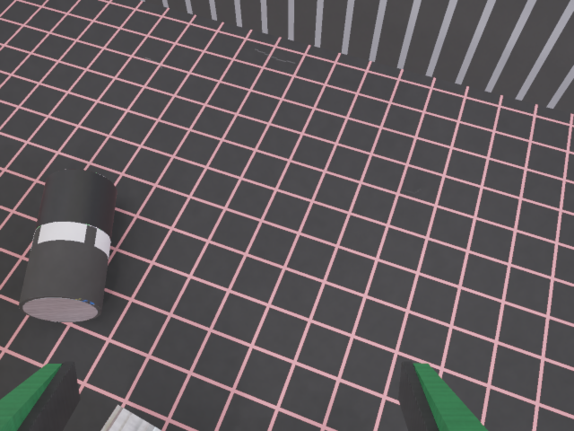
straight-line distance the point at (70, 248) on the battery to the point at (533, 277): 17 cm
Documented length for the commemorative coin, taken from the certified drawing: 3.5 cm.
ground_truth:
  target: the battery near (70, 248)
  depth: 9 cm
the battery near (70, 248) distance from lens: 9 cm
